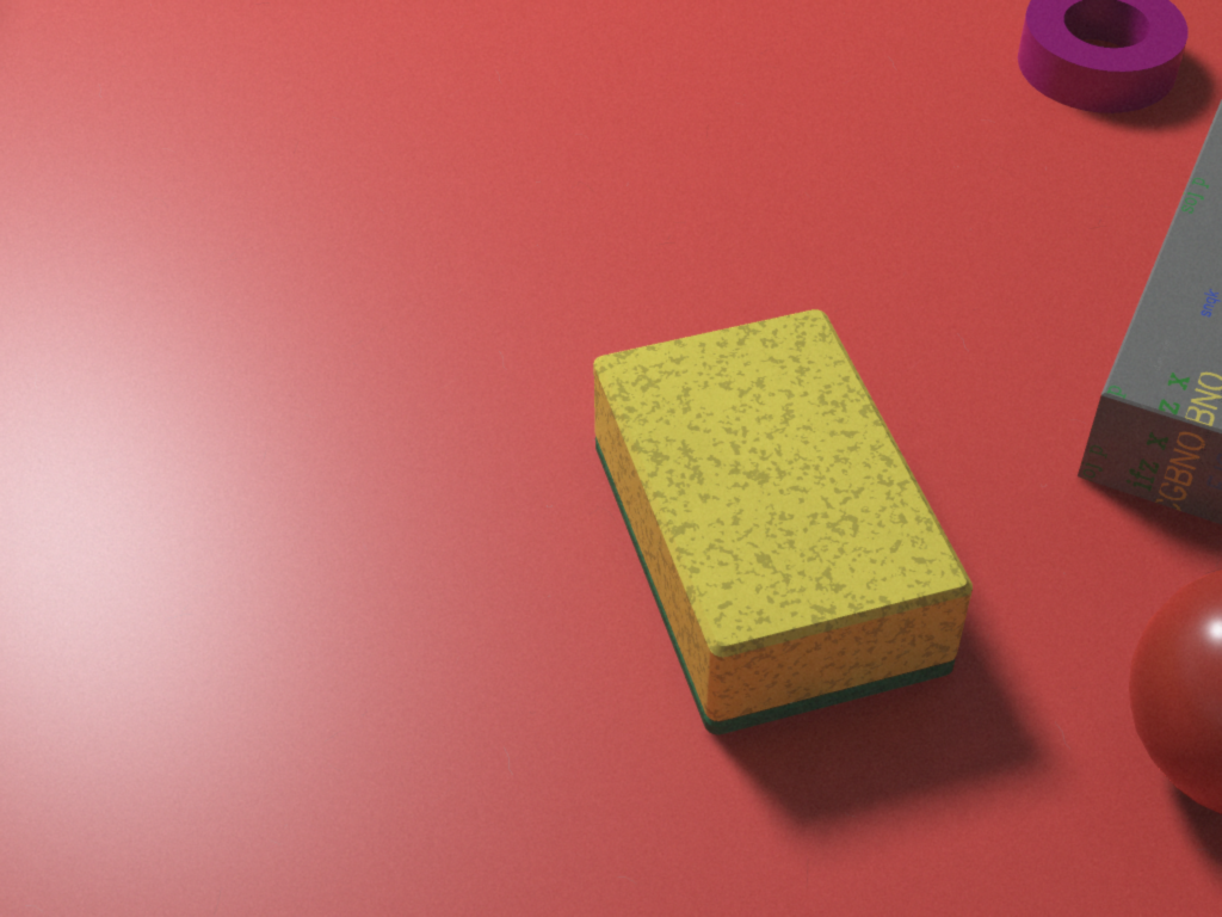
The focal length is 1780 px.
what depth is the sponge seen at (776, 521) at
around 488 mm
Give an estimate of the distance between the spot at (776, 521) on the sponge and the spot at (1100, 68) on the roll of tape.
around 267 mm
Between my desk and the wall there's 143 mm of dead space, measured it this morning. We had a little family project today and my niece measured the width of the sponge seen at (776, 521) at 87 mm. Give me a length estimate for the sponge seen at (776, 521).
around 127 mm
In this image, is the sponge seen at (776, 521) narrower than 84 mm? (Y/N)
N
